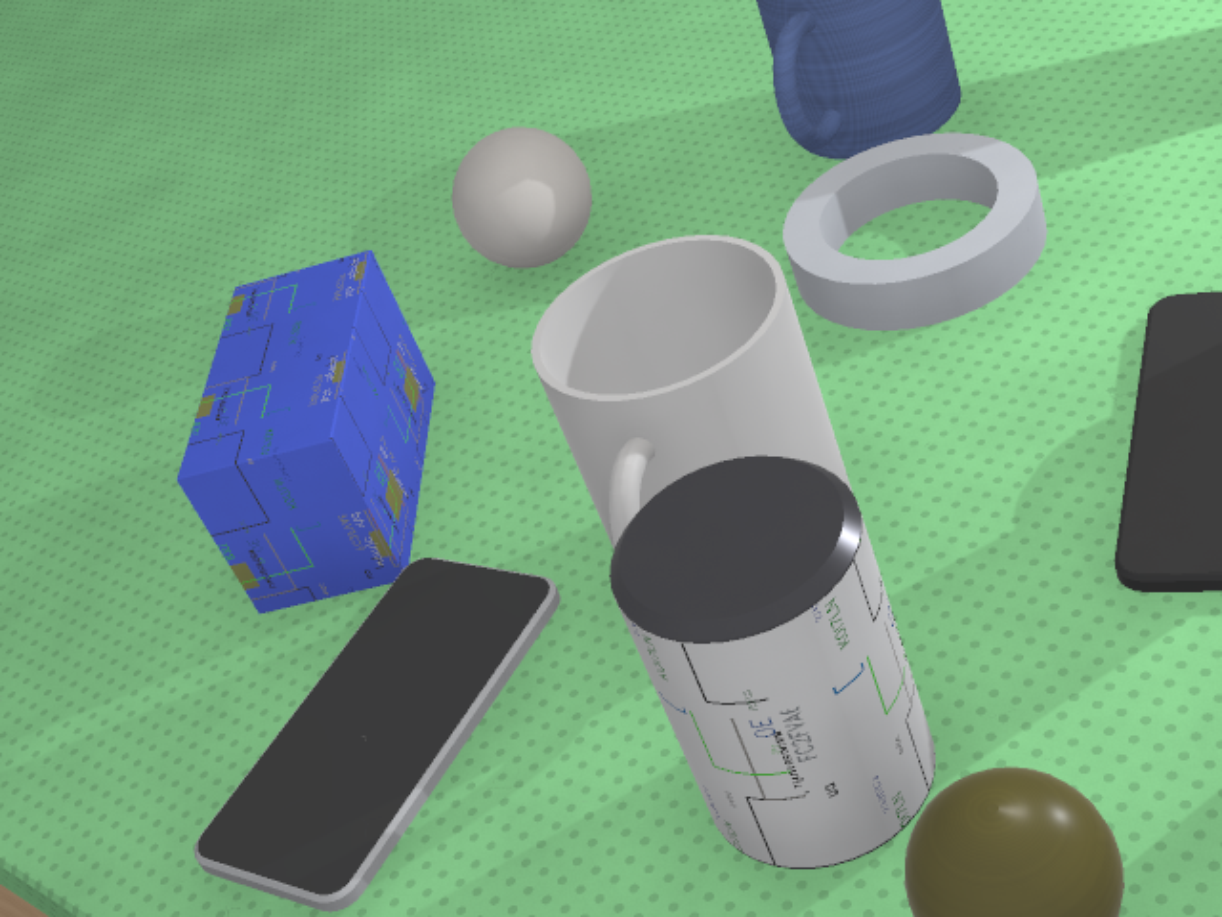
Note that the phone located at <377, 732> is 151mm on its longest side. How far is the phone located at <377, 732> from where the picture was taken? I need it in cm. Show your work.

True span ≈ 15.1 cm, as given
Opposite edges: (262, 889), (502, 570)
Span in pixels = √((502 - 262)² + (889 - 570)²) = 399 px
Focal length ≈ 1840 px
Depth = focal length · true span / span in pixels = 1840 · 15.1 / 399 = 69.6 cm
